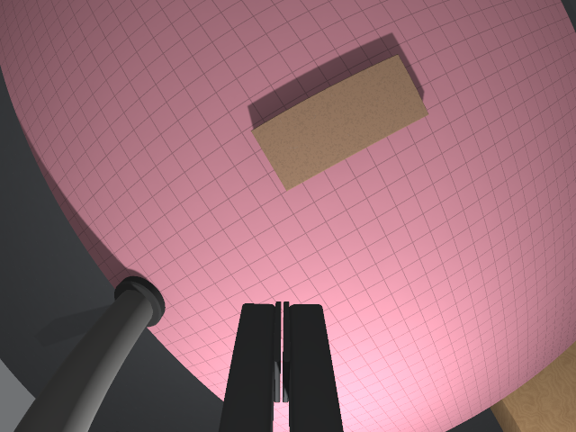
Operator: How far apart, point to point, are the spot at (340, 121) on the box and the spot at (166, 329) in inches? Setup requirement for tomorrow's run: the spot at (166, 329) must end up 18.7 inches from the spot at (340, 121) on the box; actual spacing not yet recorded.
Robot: around 16.7 inches
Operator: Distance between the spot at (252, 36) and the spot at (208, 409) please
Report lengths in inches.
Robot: around 91.9 inches
